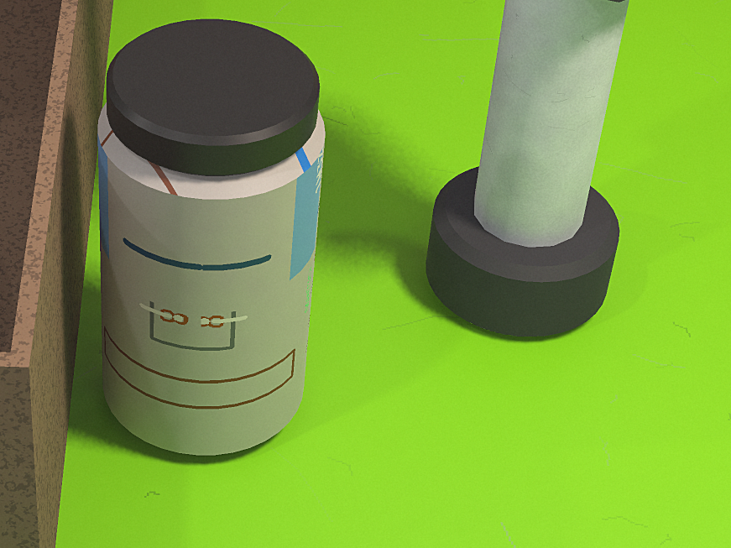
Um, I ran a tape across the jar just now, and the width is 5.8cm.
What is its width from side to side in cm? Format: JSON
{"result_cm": 5.8}
